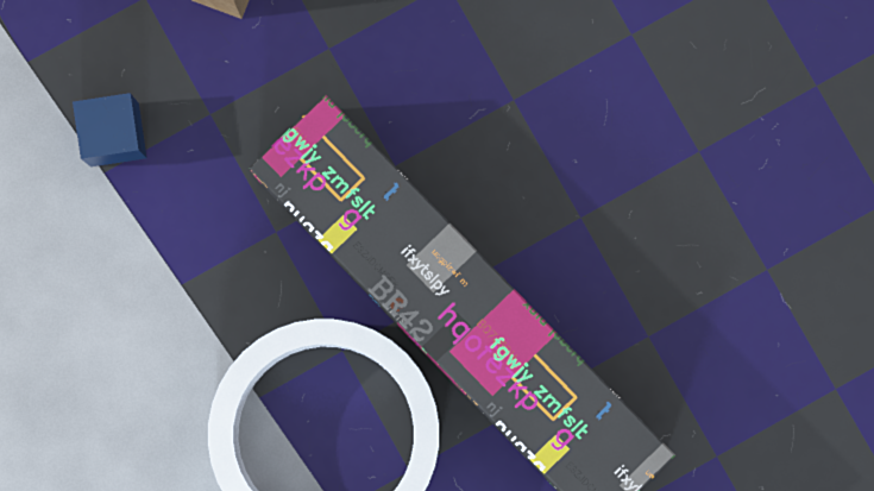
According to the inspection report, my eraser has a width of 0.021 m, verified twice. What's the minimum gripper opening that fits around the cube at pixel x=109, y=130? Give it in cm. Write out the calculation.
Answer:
Depth ≈ 82.9 cm
Edges: (78, 134), (141, 125)
Apparent span = √((141 - 78)² + (134 - 125)²) = 64 px
Focal length ≈ 1950 px
Physical span = depth · apparent span / focal length = 82.9 · 64 / 1950 = 2.7 cm
